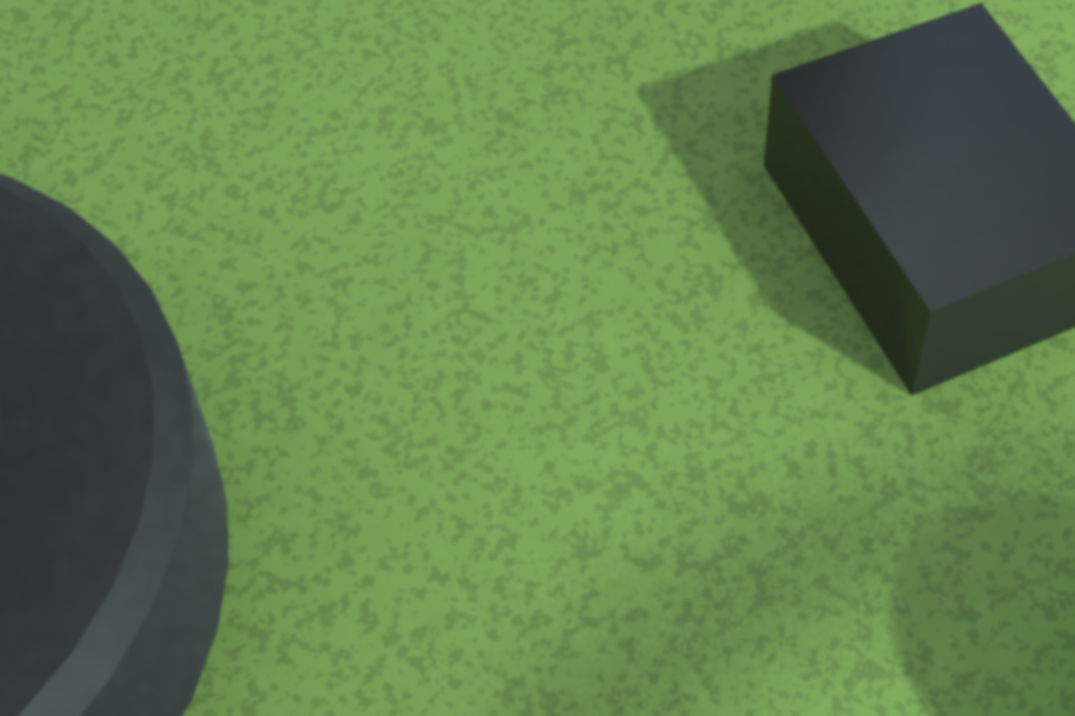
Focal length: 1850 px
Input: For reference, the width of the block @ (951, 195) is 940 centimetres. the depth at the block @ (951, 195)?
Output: 28.1 centimetres
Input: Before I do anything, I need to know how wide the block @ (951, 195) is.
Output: About 4.5 centimetres, going by the photo. Is 940 centimetres a typo?
